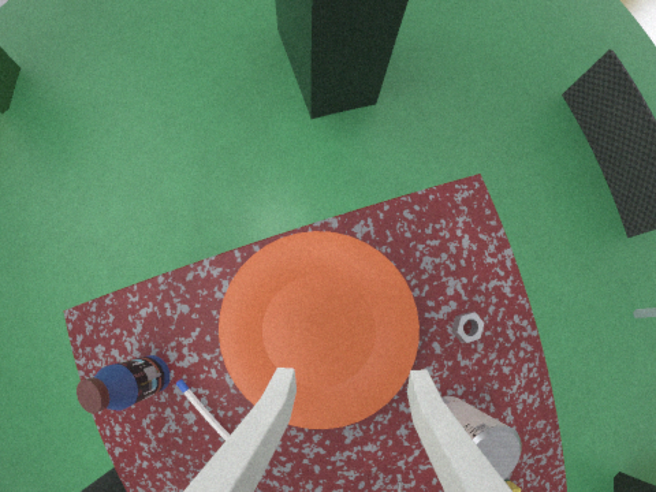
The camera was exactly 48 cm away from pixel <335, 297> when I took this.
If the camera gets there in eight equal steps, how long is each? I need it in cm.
6 cm
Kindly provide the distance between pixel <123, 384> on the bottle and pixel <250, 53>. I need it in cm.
197 cm
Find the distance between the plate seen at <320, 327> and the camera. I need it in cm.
47 cm
